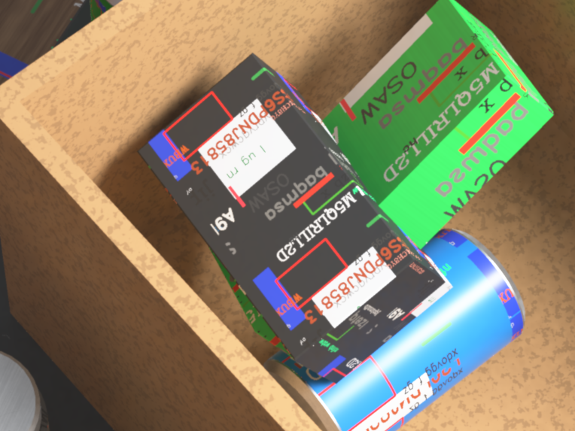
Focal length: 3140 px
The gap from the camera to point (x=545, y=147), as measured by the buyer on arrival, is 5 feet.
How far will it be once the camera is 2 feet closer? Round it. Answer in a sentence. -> It works out to 3 feet.
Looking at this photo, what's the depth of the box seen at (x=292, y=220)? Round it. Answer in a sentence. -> The z-distance from the camera to the box seen at (x=292, y=220) is 4 feet.
